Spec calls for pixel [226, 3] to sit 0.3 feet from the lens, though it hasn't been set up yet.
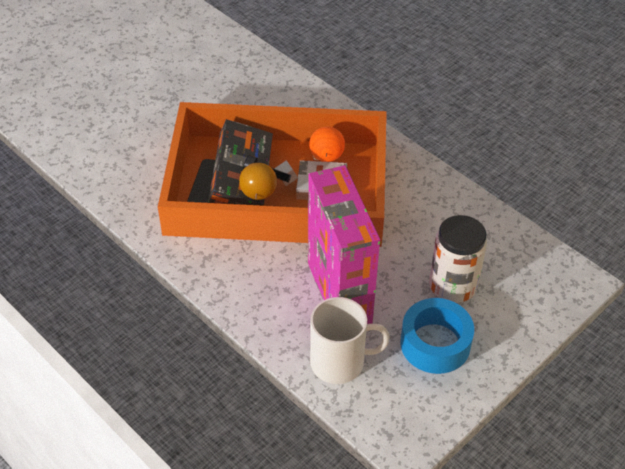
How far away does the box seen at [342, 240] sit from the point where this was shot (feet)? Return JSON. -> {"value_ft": 4.8}
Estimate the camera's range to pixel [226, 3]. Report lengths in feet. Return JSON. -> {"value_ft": 11.4}
